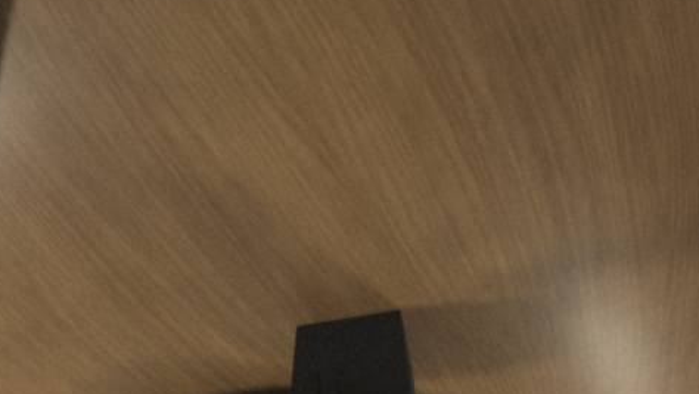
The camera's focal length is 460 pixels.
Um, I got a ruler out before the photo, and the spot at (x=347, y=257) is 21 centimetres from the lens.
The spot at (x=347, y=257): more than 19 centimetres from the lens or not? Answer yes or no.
Yes.
